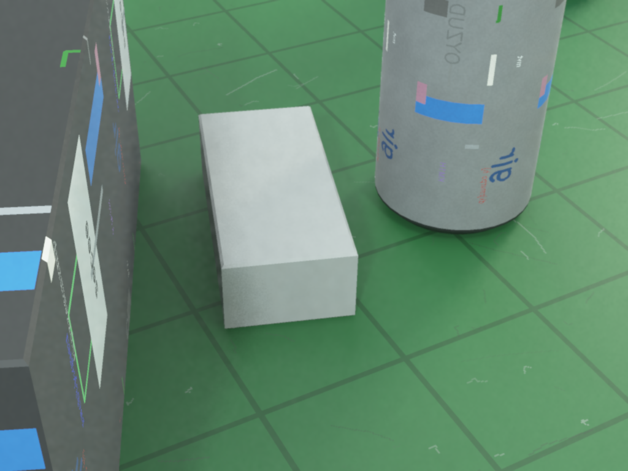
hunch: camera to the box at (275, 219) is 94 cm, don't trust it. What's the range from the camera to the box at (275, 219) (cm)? 29.2 cm.
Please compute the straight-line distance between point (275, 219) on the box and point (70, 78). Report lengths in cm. 9.4 cm.
